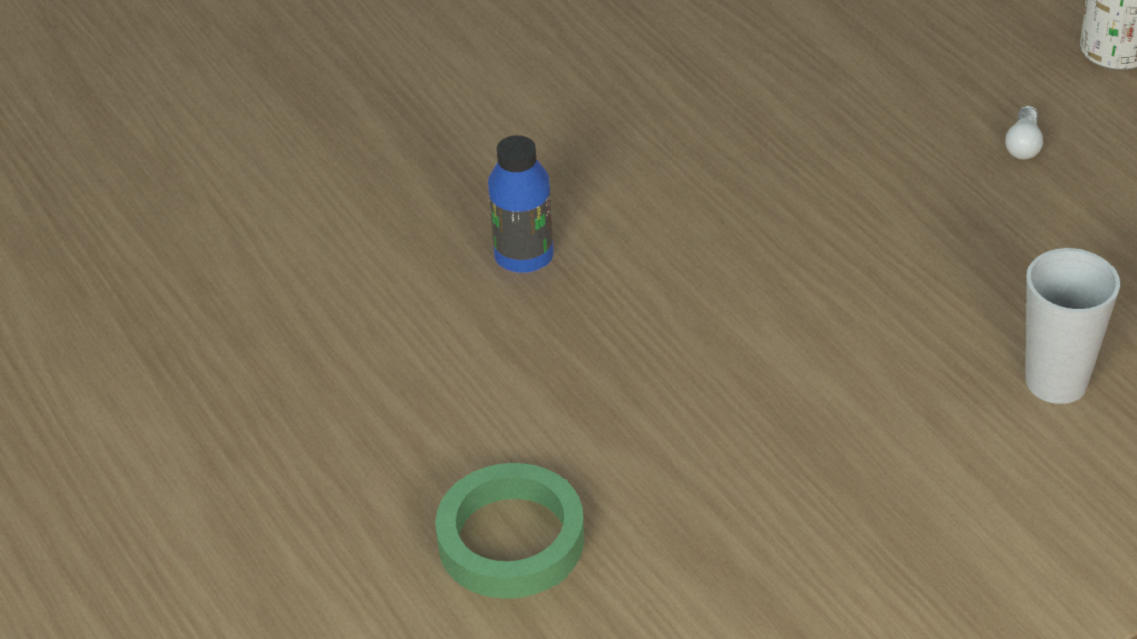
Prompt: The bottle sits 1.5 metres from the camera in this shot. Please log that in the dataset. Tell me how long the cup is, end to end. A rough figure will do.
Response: 0.1 metres

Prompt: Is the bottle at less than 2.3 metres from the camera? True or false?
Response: true

